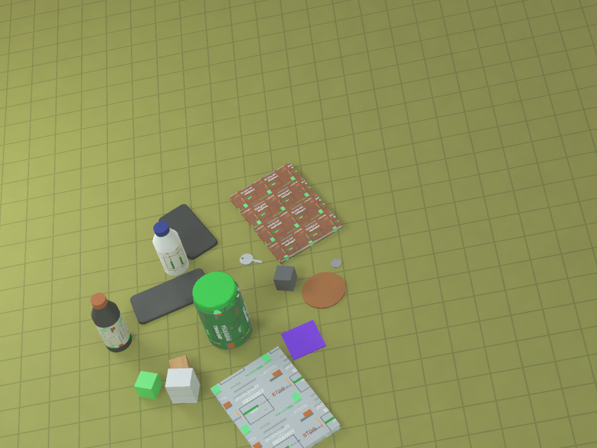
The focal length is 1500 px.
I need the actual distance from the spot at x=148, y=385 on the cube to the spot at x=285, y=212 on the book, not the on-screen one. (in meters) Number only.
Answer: 0.48
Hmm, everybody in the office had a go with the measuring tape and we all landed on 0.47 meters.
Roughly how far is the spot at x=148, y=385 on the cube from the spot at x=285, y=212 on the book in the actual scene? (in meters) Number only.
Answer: 0.47
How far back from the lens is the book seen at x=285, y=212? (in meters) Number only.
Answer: 3.02
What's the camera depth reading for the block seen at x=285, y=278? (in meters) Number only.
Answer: 2.88
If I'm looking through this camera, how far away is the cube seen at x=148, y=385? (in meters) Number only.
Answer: 2.78
